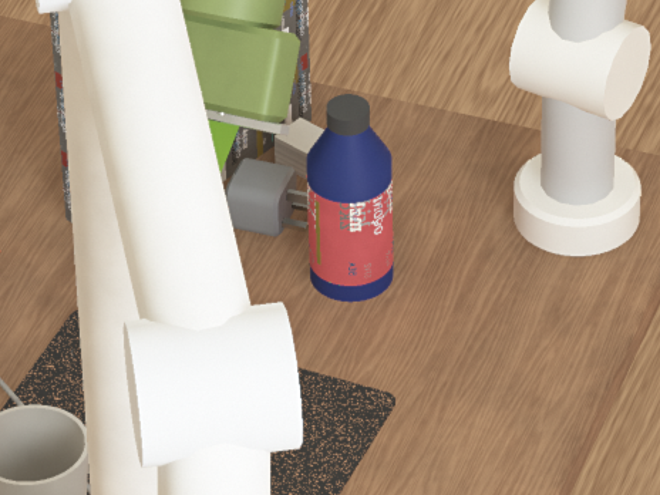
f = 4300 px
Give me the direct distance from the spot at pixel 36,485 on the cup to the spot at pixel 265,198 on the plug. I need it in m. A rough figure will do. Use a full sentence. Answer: The direct distance between the spot at pixel 36,485 on the cup and the spot at pixel 265,198 on the plug works out to 0.4 m.
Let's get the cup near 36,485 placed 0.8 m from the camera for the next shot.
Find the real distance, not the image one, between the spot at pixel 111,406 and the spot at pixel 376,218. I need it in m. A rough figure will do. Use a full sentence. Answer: From the spot at pixel 111,406 to the spot at pixel 376,218 it is 0.6 m.
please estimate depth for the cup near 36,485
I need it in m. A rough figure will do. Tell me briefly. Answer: The depth of the cup near 36,485 is 2.7 m.
